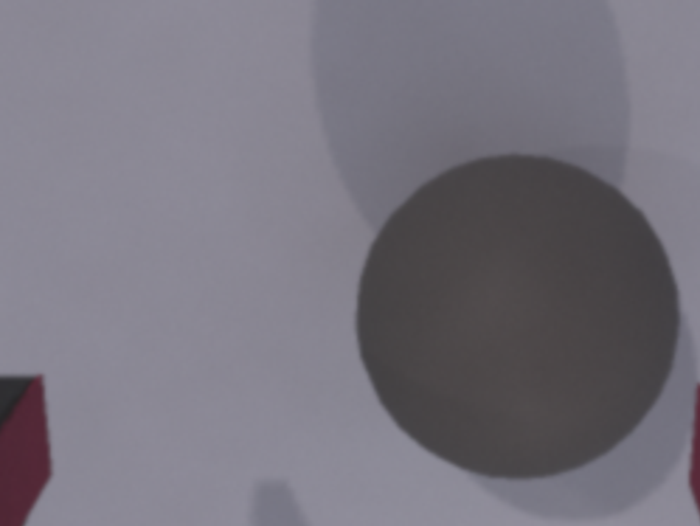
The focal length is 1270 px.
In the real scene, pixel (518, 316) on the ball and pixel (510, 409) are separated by 15 mm, point to point.
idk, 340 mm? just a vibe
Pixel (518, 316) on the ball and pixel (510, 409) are 15 mm apart.
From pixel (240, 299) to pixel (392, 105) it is 51 mm.
